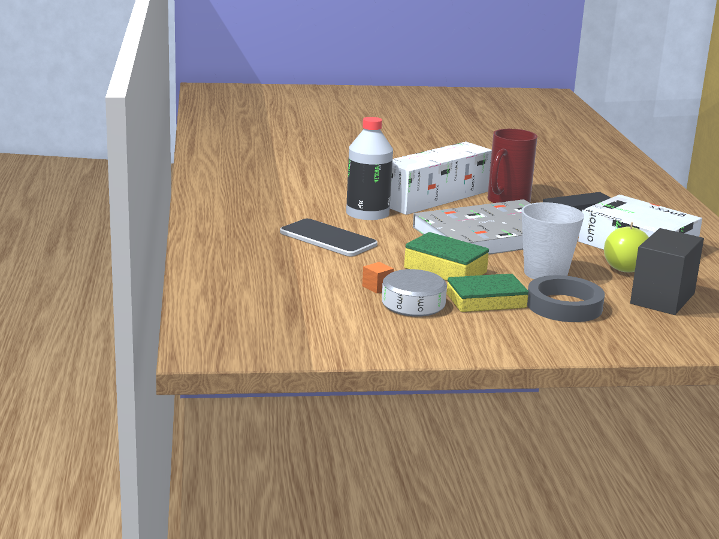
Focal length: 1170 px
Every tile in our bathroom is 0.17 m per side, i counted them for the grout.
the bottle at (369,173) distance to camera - 1.83 m.
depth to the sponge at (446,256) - 1.63 m.
